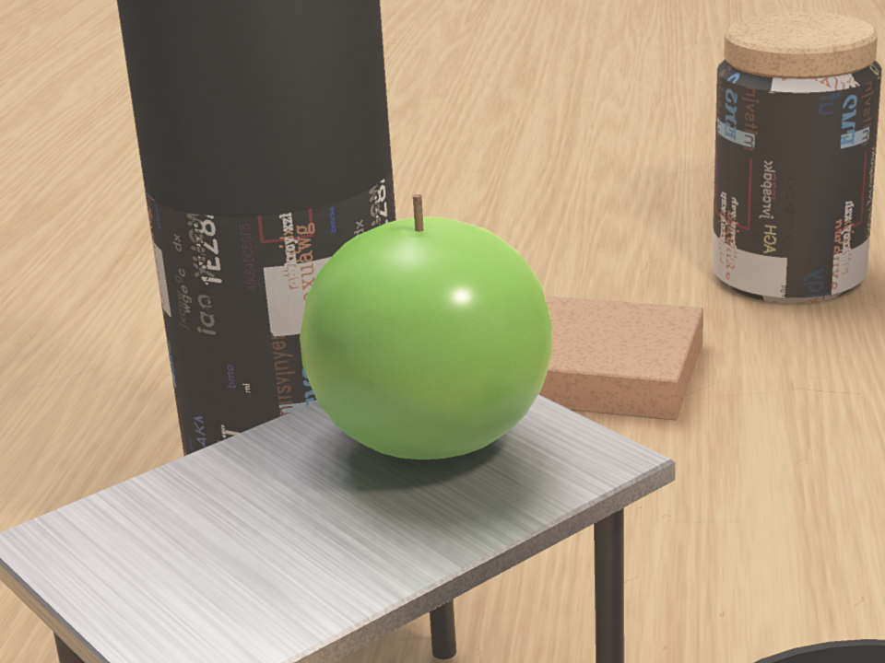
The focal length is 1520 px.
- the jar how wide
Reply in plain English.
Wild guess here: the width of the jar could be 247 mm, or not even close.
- 79 mm, roughly.
